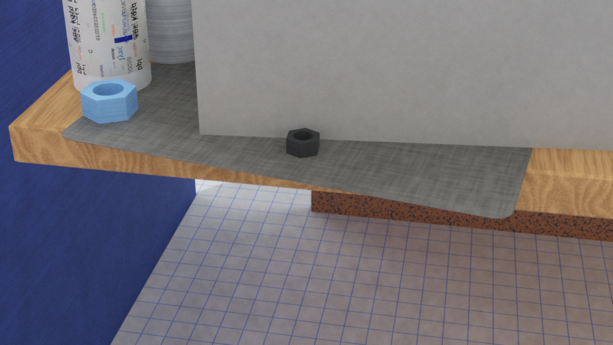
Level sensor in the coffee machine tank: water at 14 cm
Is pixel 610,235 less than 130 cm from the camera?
no
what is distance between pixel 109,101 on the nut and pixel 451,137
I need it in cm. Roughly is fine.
22 cm
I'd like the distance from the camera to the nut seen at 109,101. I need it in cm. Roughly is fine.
57 cm
